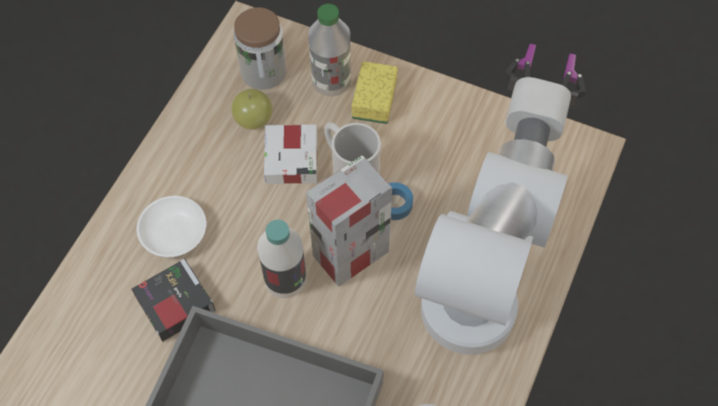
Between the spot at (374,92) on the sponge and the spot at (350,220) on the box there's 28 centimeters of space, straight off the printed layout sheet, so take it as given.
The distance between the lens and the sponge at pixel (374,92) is 128 centimeters.
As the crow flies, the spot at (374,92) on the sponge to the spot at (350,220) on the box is 28 centimeters.
